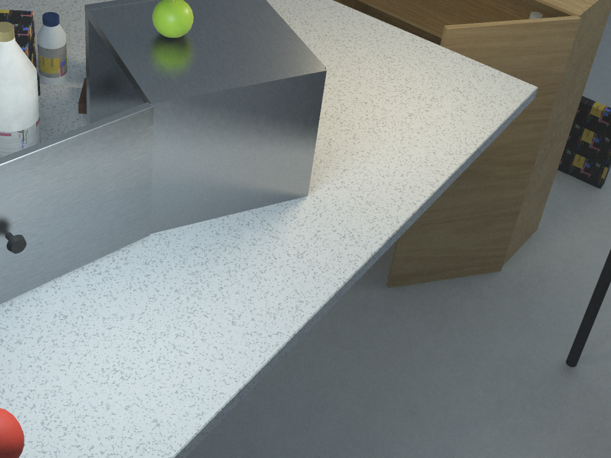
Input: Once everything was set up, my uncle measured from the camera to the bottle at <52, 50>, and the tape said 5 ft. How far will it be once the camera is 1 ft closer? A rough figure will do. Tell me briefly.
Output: It works out to 4 ft.
